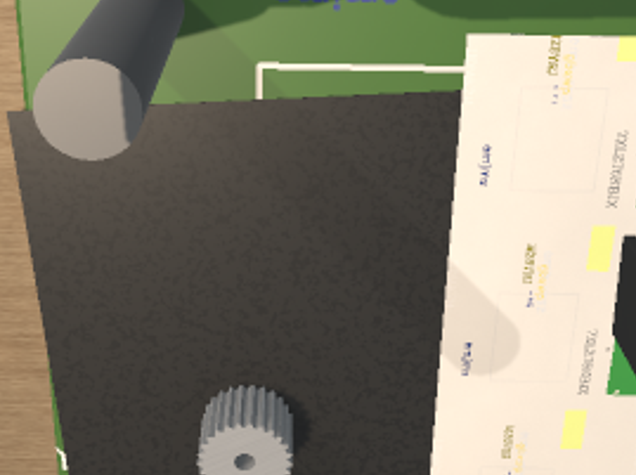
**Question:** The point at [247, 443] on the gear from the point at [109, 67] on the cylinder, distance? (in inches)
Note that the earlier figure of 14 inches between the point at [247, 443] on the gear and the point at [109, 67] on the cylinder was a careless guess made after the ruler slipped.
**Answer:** 7

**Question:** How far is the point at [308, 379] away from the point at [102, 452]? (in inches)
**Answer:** 3.3

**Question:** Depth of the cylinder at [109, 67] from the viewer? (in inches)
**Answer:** 8.3

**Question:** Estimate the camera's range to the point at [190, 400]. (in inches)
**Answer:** 14.4

